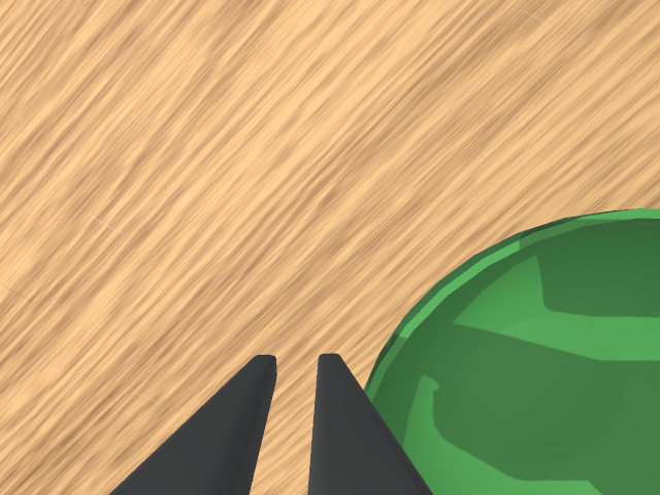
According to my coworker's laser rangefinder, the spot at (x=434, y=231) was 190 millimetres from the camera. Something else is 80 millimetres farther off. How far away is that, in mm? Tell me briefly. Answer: It works out to 270 millimetres.
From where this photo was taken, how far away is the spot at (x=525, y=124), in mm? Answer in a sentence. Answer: The z-distance from the camera to the spot at (x=525, y=124) is 181 millimetres.
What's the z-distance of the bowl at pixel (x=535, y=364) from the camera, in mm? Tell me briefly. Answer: The depth at the bowl at pixel (x=535, y=364) is 198 millimetres.
